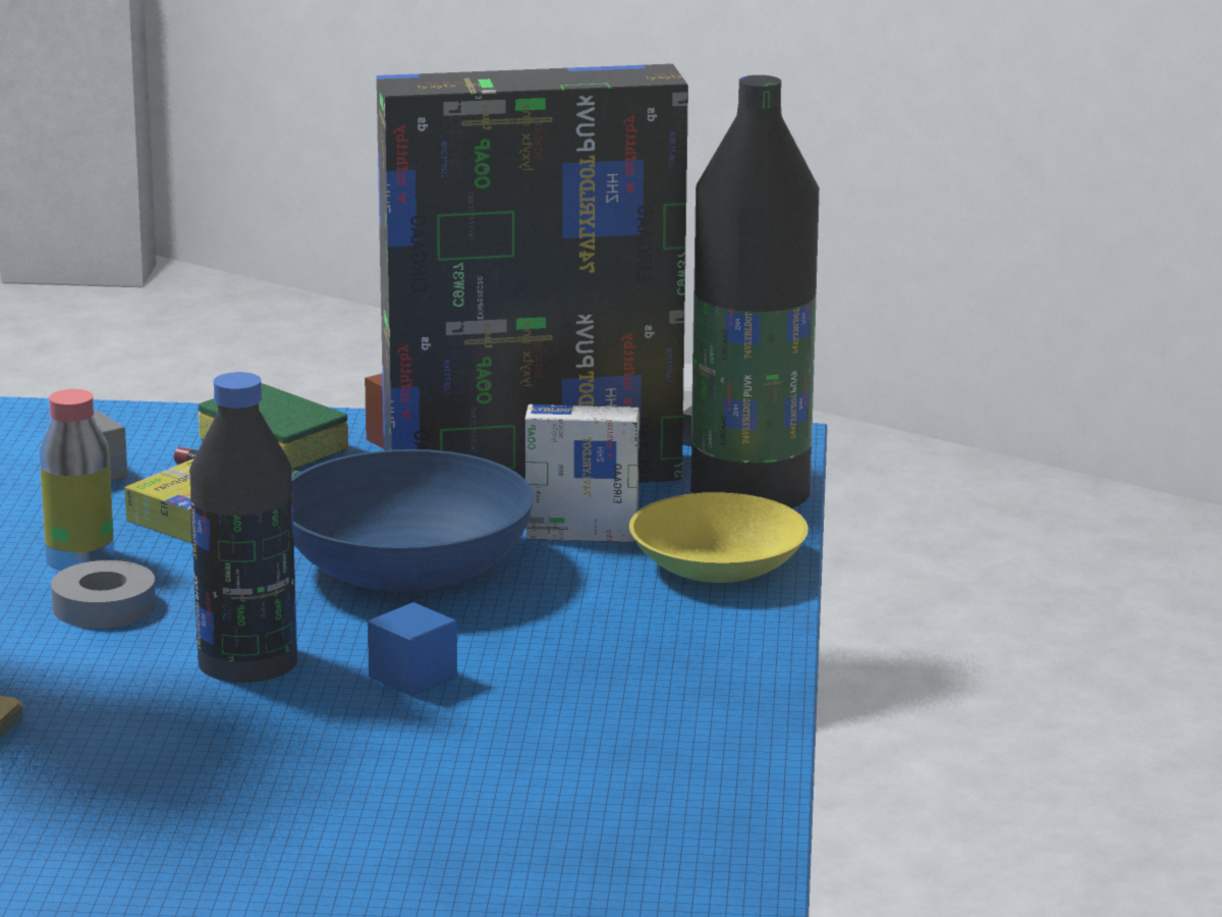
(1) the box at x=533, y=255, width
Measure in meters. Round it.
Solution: 0.2 m
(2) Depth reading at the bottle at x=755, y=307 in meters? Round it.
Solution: 2.4 m
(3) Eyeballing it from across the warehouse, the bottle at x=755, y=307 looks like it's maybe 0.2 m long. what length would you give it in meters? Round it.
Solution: 0.3 m
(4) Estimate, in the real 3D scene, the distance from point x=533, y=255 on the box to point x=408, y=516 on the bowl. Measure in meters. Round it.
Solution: 0.2 m
